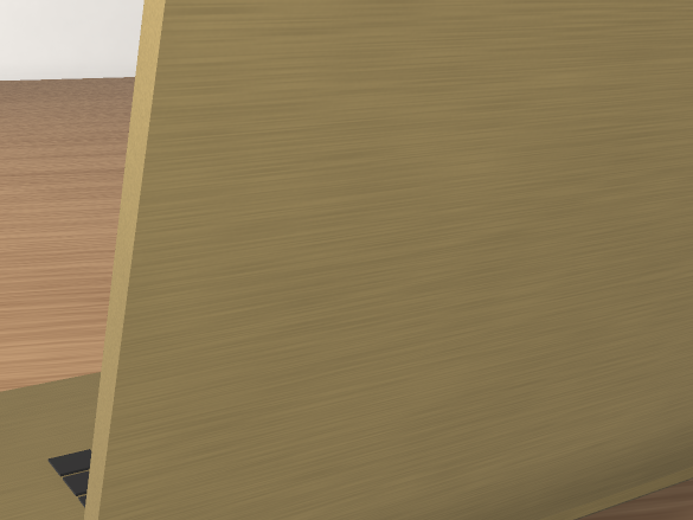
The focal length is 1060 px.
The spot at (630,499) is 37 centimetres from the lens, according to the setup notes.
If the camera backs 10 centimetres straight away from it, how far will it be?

47 centimetres

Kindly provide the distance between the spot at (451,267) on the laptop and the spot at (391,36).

6.7 centimetres

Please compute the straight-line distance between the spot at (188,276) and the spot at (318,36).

5.2 centimetres

